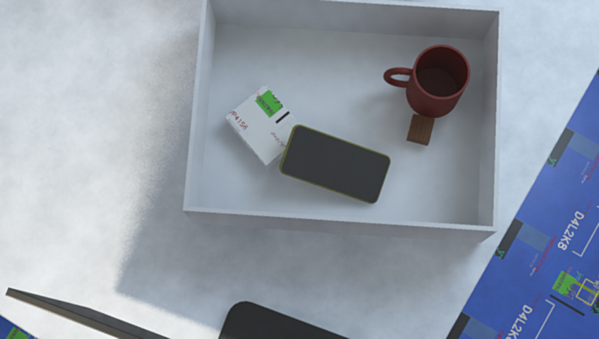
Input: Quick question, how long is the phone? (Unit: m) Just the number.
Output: 0.15
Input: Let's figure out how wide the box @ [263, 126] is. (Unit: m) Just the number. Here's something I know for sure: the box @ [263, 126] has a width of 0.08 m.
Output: 0.08
